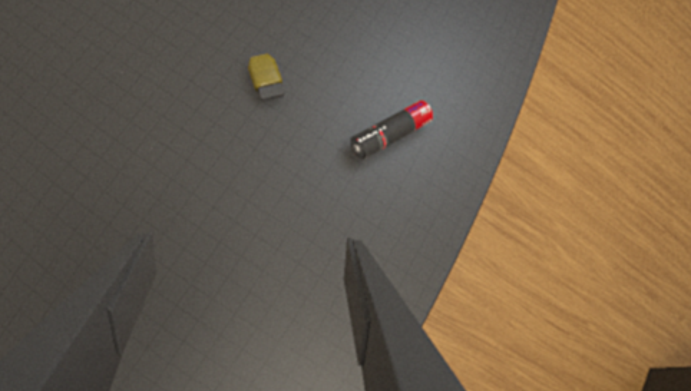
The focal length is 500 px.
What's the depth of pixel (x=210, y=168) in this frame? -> Approximately 33.2 cm
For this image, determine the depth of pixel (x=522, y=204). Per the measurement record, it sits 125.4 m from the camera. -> That 125.4 m doesn't fit this picture. I'd estimate 125.4 cm.
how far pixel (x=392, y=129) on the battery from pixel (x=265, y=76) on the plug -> Approximately 9.9 cm
